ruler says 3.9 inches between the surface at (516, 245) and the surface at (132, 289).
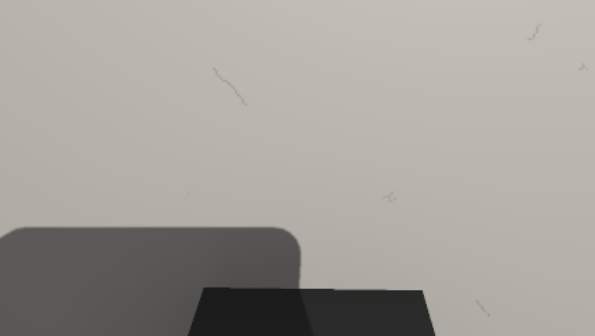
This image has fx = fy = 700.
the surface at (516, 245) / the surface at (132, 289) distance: 3.9 inches.
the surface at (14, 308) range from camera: 7.2 inches.
